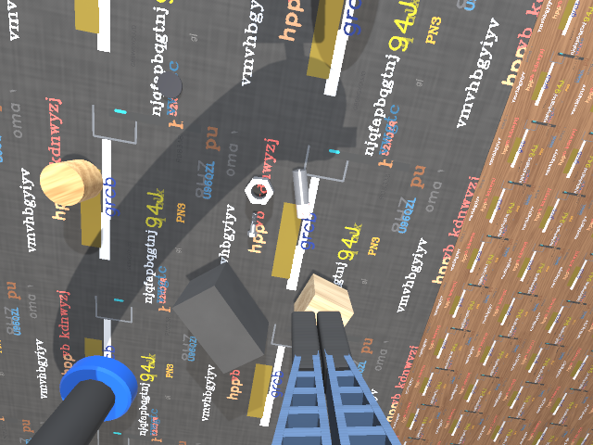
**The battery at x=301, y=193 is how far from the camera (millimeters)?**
321

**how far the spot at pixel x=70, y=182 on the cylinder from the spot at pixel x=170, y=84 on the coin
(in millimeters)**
134

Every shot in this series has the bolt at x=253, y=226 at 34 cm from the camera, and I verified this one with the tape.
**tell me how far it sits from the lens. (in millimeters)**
340

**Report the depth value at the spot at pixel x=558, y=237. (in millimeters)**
1236

